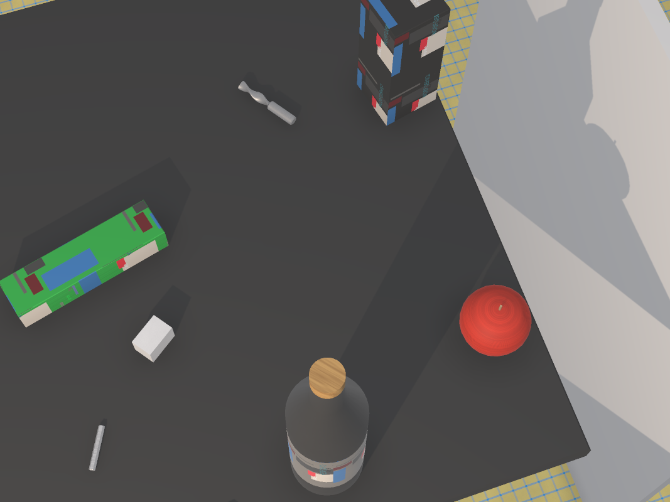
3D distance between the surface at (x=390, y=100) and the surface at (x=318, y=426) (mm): 454
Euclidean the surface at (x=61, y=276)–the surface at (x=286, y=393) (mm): 271
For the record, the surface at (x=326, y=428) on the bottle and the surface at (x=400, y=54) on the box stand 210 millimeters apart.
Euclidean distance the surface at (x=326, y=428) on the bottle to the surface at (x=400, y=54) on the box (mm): 210
